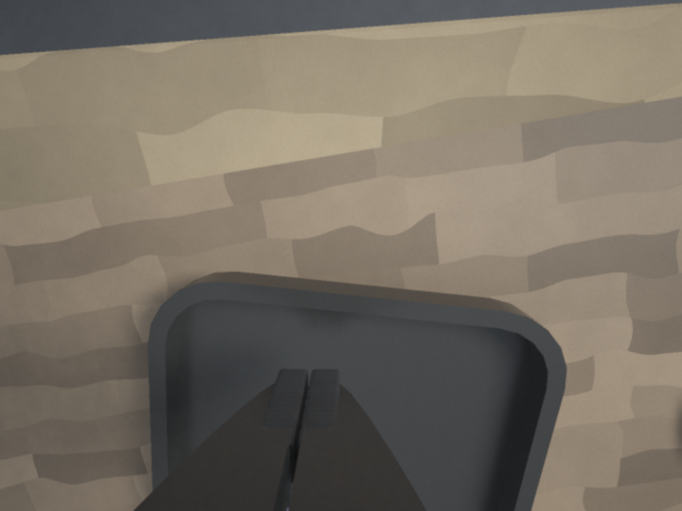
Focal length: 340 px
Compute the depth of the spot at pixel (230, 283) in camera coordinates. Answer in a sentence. It's 12 centimetres away.
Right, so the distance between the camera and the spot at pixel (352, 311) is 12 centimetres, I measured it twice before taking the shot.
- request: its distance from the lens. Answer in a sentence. The answer is 12 centimetres.
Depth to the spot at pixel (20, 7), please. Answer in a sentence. It's 88 centimetres away.
